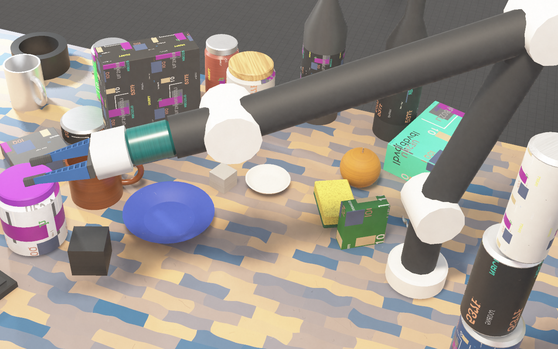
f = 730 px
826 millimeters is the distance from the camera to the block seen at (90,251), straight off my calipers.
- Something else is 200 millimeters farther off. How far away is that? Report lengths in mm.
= 1026
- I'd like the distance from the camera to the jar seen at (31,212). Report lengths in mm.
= 821
